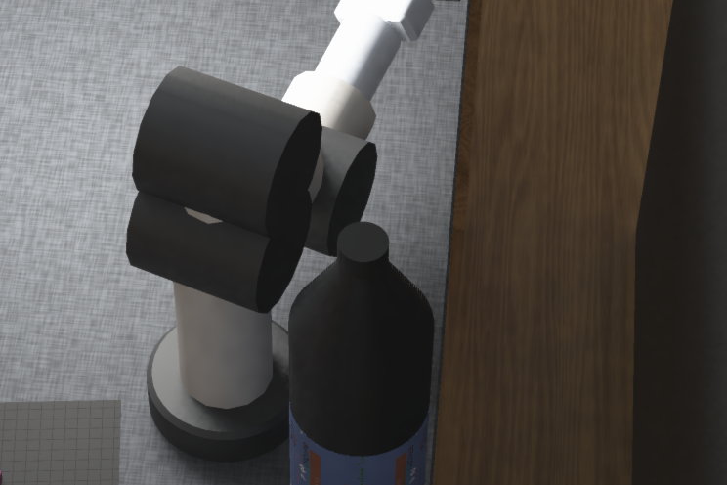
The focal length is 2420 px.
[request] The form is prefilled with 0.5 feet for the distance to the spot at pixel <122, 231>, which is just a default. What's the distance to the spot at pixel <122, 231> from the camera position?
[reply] About 5.9 feet
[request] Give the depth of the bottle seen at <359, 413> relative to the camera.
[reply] About 4.8 feet
